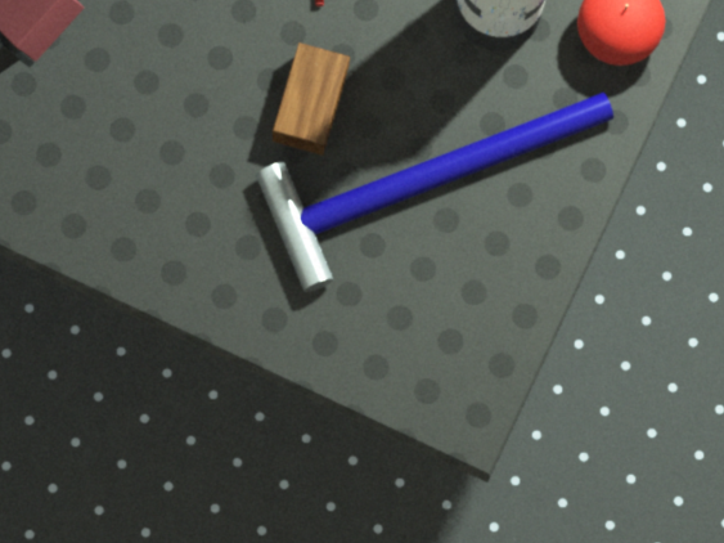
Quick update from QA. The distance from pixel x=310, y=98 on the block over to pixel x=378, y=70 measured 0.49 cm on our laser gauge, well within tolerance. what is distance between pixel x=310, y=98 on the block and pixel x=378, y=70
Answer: It looks closer to 8 cm, so I'd double-check that 0.49 cm.
